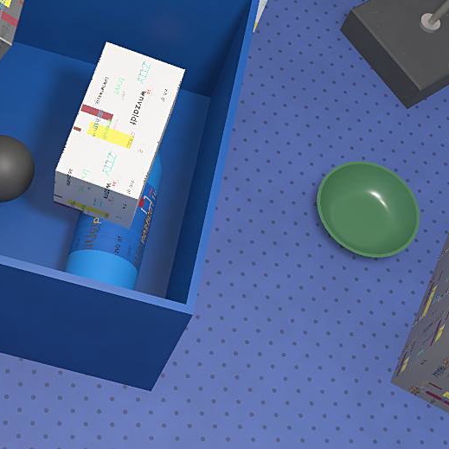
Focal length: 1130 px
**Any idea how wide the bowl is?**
around 9.7 centimeters

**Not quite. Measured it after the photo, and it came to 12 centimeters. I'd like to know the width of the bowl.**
12 centimeters

